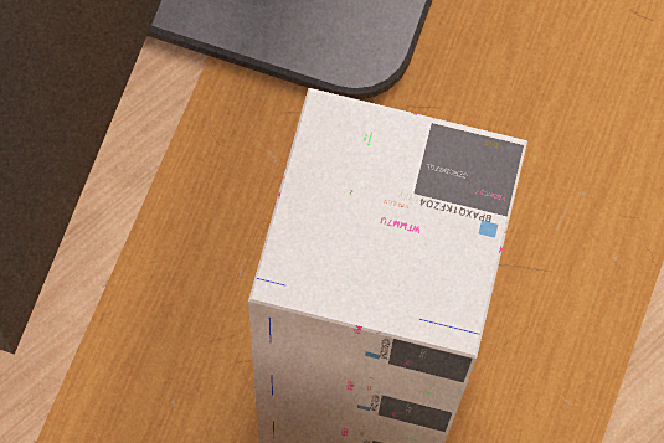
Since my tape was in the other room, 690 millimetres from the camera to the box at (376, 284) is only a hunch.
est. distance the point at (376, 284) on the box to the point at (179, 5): 284 millimetres.
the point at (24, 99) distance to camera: 517 millimetres.
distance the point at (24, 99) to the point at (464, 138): 136 millimetres.
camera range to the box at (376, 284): 543 millimetres.
